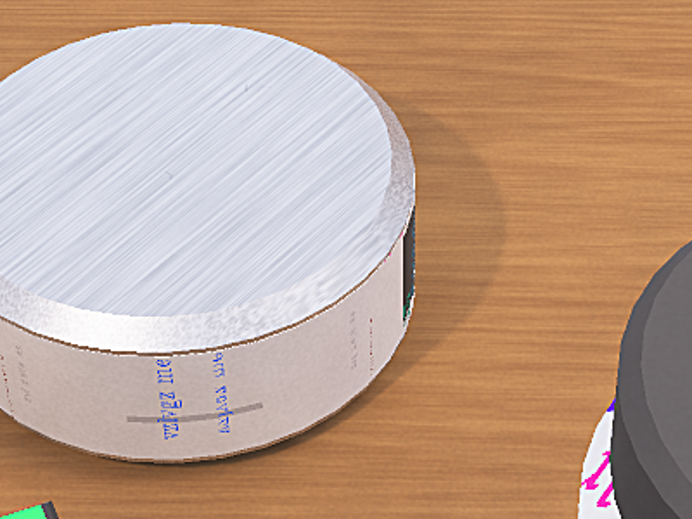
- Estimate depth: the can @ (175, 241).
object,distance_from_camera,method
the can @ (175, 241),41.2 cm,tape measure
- 41.2 cm
